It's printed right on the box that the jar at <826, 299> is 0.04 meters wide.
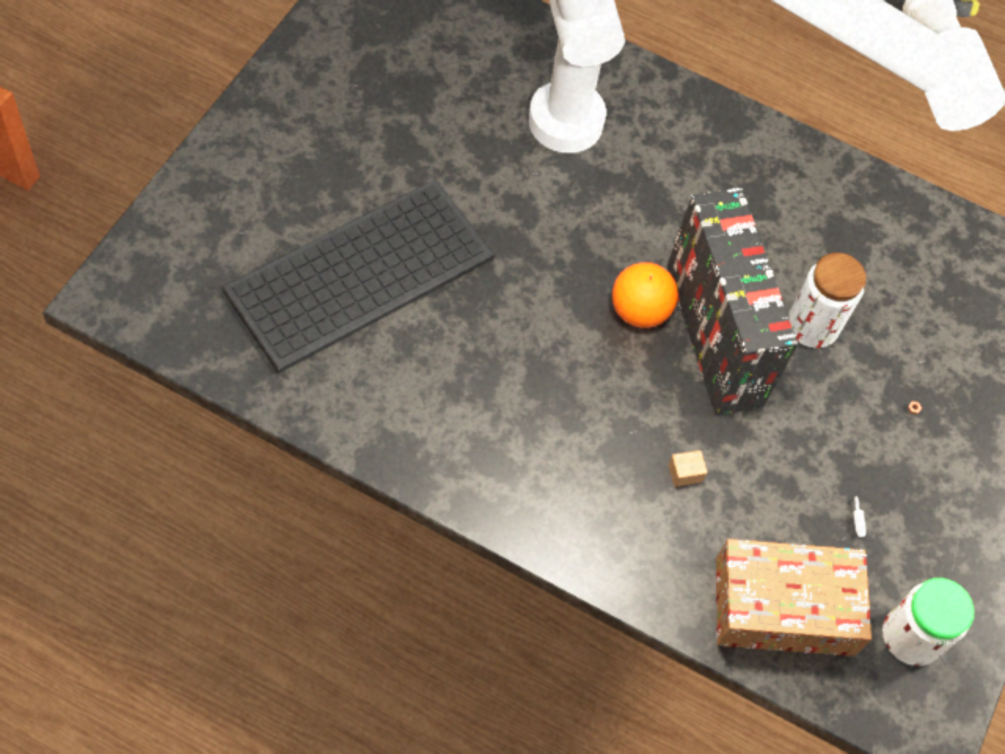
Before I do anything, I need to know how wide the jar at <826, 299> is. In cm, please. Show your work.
True size ≈ 4.0 cm (as stated)
So the width is 4.0 cm.
